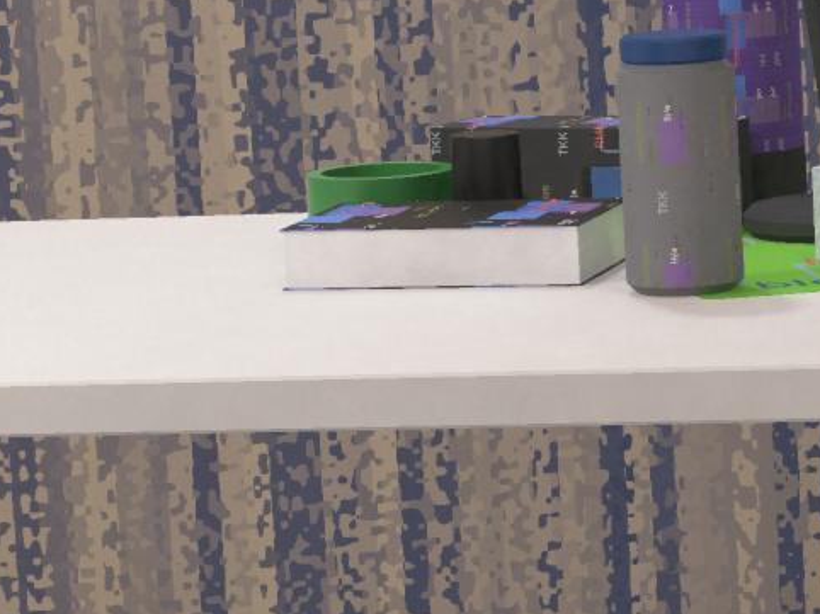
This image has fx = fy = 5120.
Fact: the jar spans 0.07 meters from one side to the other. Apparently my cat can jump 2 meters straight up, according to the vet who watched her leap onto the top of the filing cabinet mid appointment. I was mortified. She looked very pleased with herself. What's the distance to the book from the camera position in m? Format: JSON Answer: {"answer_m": 3.2}
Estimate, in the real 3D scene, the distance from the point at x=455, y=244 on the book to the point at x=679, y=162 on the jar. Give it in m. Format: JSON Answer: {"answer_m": 0.18}
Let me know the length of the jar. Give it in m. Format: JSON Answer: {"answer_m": 0.16}
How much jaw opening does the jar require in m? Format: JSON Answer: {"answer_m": 0.07}
